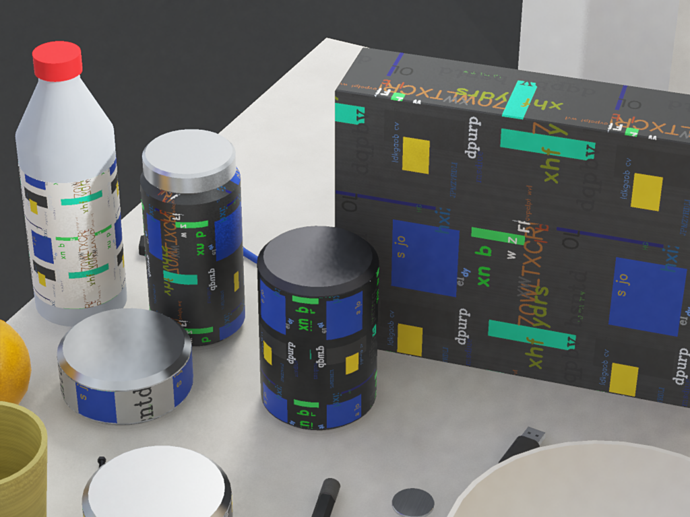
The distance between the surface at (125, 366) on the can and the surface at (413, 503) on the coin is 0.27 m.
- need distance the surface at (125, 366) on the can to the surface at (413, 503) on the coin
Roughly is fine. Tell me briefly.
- 0.27 m, as you mentioned.
